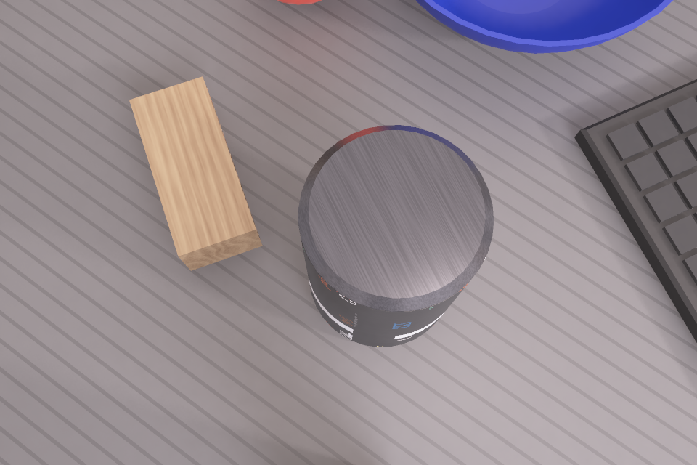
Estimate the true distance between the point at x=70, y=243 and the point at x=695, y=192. 329 millimeters.
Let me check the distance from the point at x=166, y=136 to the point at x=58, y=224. 78 millimeters.
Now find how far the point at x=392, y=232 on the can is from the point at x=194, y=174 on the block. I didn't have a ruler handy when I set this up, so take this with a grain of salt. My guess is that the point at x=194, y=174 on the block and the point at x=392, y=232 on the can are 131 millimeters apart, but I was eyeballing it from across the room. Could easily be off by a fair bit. 133 millimeters.
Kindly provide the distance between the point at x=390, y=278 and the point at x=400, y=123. 159 millimeters.
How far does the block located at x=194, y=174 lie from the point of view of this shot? 346 millimeters.
